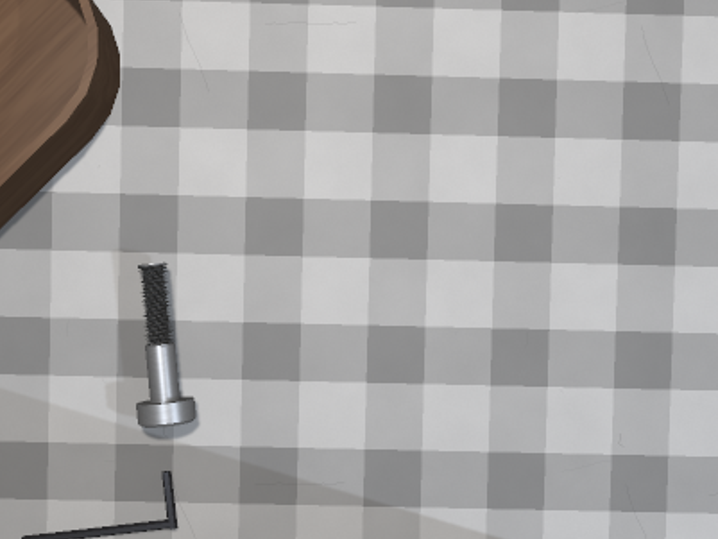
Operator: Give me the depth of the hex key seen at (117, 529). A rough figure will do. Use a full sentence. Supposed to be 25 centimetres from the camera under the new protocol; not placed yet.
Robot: The camera is separated from the hex key seen at (117, 529) by 37 centimetres.
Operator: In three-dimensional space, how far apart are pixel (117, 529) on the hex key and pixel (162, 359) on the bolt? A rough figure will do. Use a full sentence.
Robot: The distance from pixel (117, 529) on the hex key to pixel (162, 359) on the bolt is 7 centimetres.
